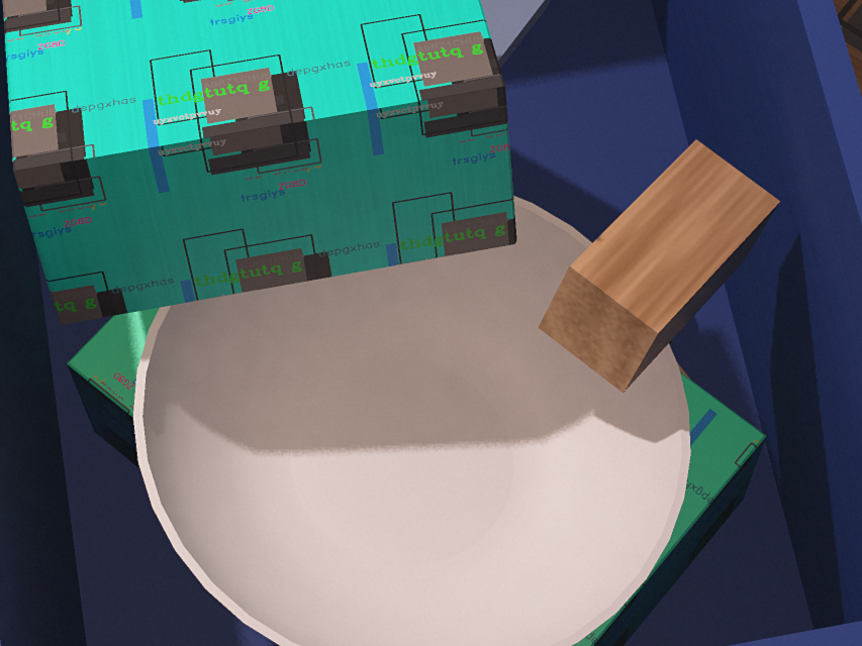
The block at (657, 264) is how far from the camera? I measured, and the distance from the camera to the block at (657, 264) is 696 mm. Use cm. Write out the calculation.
Distance ≈ 69.6 cm, as given
So the depth is 69.6 cm.
